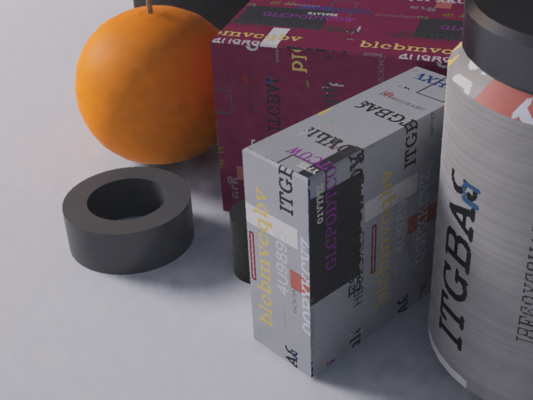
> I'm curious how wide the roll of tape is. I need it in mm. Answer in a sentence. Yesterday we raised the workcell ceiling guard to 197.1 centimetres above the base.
The physical width of the roll of tape comes out to 49 mm.
